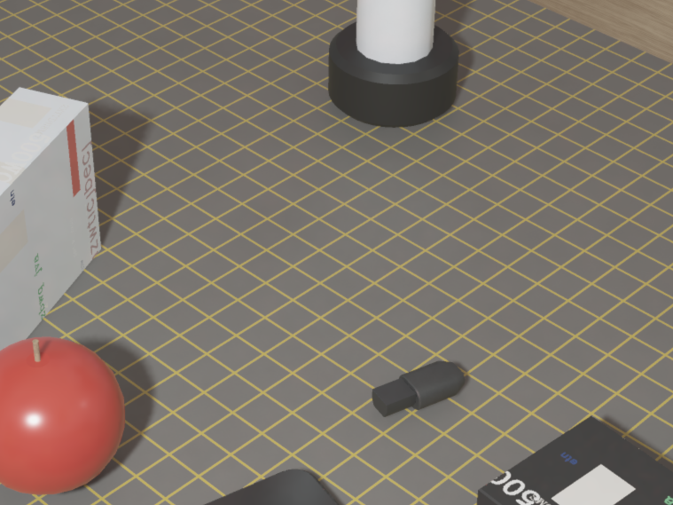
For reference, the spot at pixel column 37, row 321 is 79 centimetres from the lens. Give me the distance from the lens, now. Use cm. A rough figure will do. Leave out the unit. 79
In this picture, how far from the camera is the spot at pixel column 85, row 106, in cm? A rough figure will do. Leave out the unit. 79
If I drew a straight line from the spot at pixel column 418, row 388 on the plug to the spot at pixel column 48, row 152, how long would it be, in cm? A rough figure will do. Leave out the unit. 20
